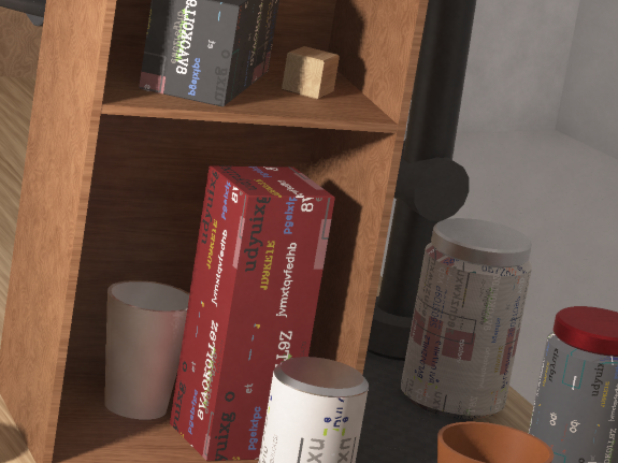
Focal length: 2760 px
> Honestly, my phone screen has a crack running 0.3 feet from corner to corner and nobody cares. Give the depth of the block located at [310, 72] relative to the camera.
roughly 6.5 feet
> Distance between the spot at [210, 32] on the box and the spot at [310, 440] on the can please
roughly 1 foot
